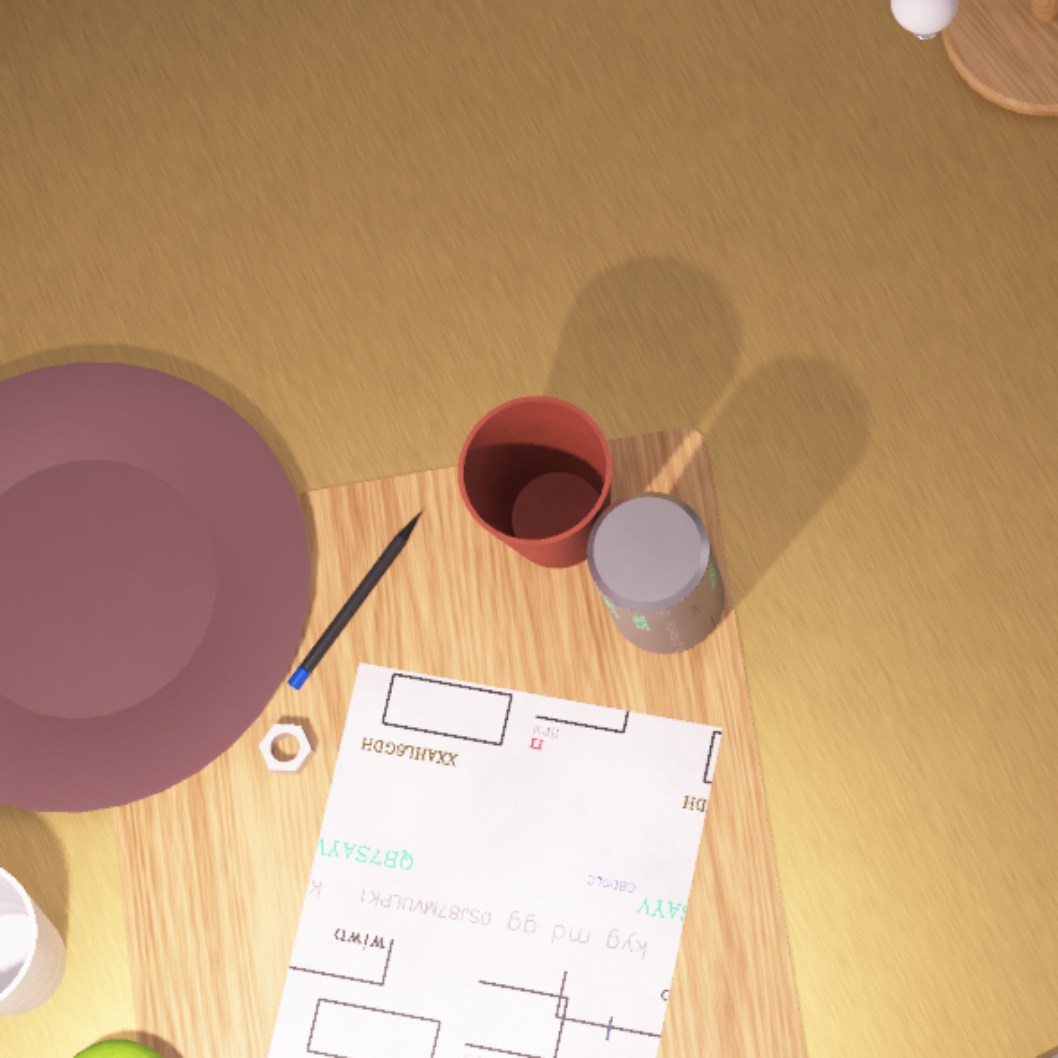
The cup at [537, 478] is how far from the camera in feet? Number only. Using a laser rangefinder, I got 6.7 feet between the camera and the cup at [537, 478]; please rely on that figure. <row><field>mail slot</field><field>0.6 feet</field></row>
6.7
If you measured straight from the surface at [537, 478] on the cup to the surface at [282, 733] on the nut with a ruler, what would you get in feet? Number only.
0.7
